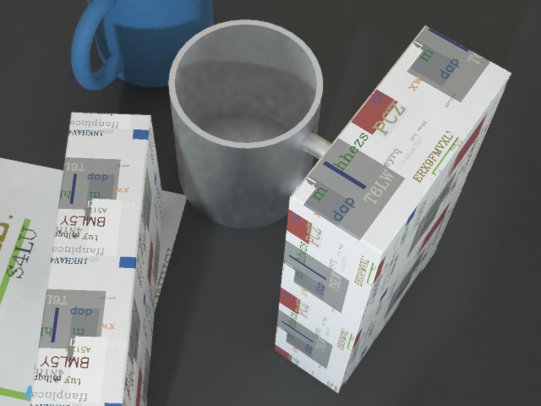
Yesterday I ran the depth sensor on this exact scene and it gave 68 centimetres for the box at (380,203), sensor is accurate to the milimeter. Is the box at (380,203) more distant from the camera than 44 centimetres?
Yep.

